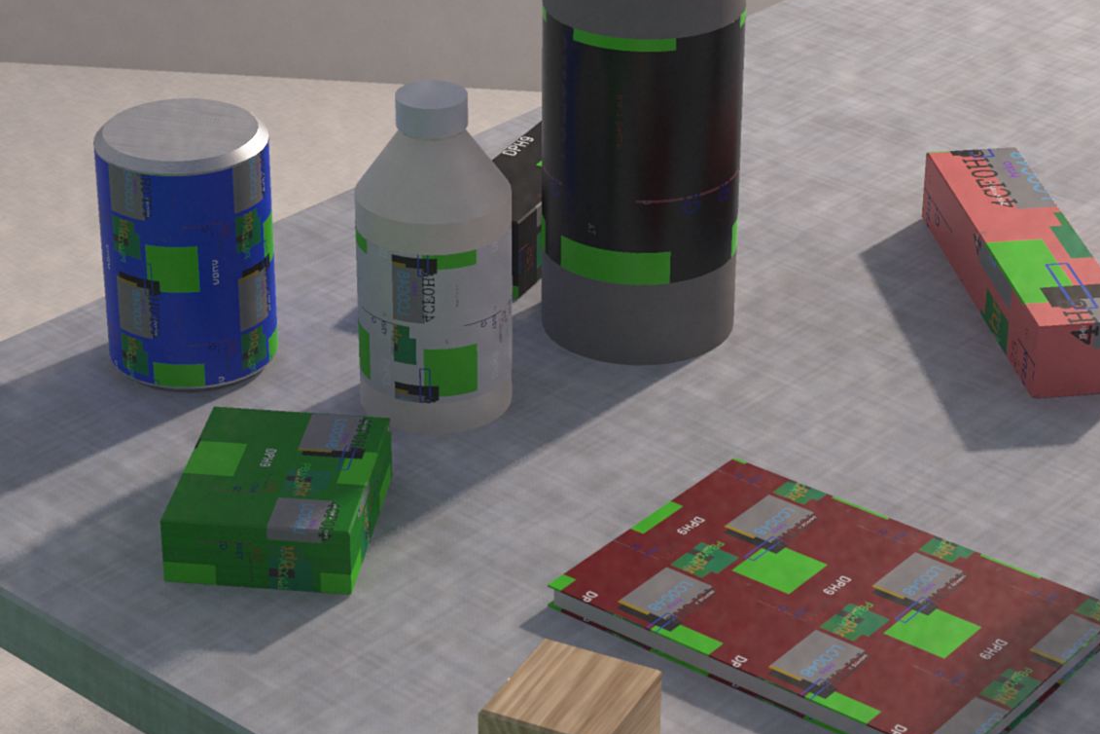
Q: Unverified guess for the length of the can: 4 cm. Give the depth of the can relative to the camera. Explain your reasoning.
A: True span ≈ 12.7 cm
Endpoints: (179, 98), (192, 391)
Apparent span = √((192 - 179)² + (391 - 98)²) = 293 px
Focal length ≈ 2910 px
Distance from the camera = focal length · true span / apparent span = 2910 · 12.7 / 293 = 126.1 cm
